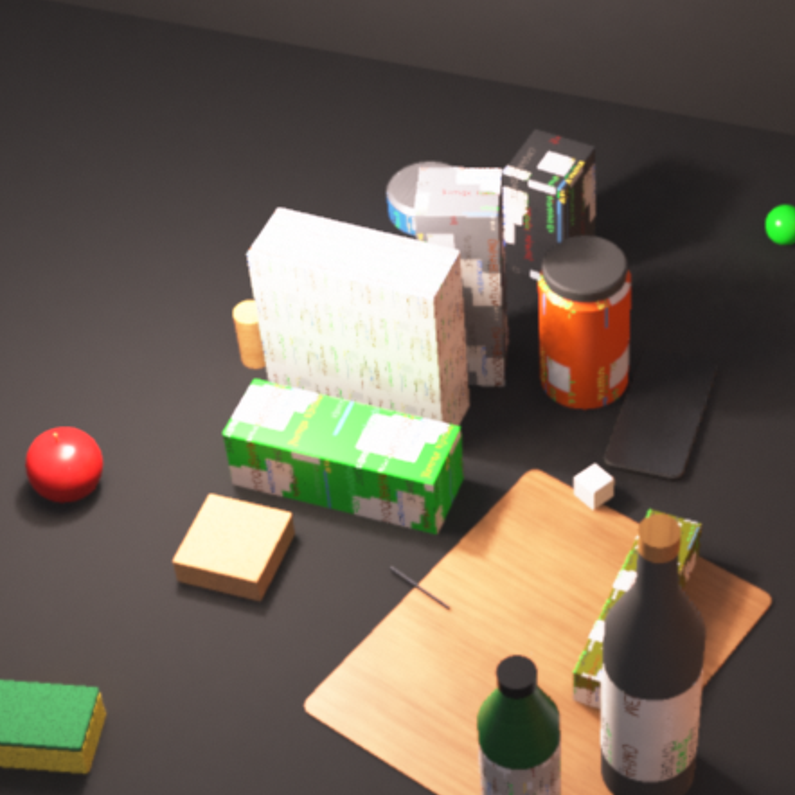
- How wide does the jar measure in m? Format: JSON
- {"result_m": 0.08}
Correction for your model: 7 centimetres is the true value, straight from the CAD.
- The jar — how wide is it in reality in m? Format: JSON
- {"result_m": 0.07}
